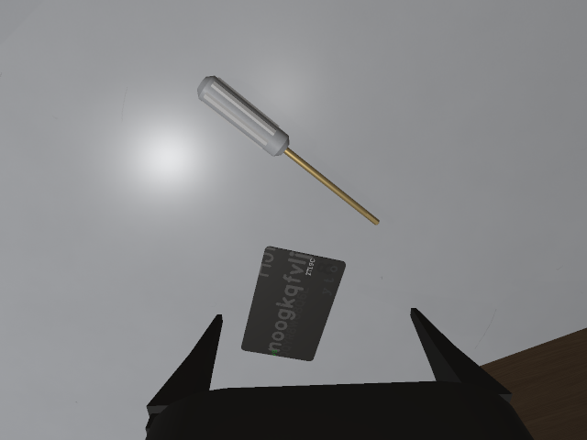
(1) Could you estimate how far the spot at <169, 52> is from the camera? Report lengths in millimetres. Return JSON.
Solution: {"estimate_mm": 175}
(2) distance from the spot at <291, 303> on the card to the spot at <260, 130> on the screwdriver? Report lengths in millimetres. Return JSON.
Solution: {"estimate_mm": 119}
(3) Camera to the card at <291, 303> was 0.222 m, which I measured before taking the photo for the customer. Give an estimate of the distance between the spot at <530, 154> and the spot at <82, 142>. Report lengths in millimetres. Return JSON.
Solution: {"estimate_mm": 241}
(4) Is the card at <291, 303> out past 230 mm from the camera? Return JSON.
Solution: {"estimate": false}
